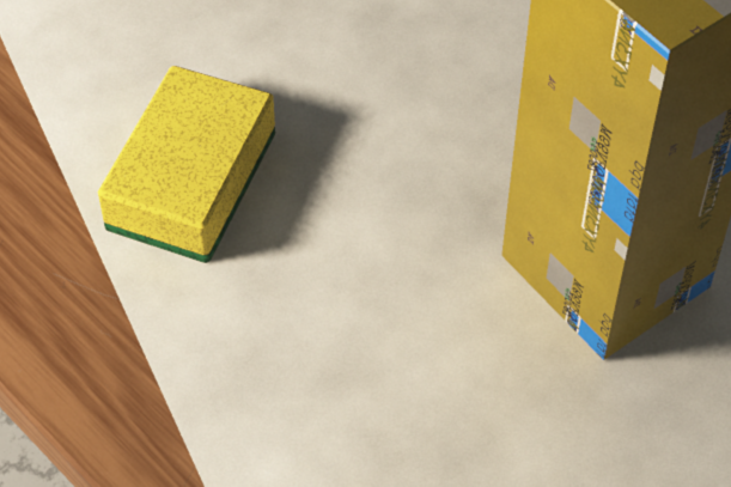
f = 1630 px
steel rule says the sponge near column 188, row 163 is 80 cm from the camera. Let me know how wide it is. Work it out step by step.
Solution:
Distance ≈ 80.0 cm (your figure)
Edges: (131, 132), (245, 191)
Span in pixels = √((245 − 131)² + (191 − 132)²) = 128 px
Actual span = distance × span in pixels ÷ focal length = 80.0 × 128 ÷ 1630 = 6.3 cm
